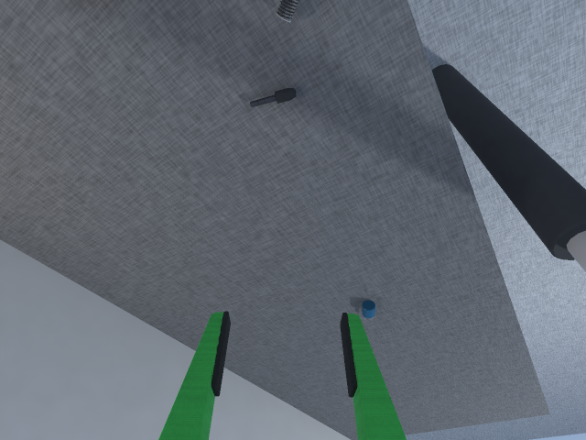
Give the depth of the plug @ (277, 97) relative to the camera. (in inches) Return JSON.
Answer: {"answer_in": 13.7}
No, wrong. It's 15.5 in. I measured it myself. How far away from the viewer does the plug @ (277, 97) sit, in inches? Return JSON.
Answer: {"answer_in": 15.5}
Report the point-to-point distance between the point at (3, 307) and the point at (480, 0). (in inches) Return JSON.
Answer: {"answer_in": 53.9}
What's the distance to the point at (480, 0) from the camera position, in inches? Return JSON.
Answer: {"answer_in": 37.1}
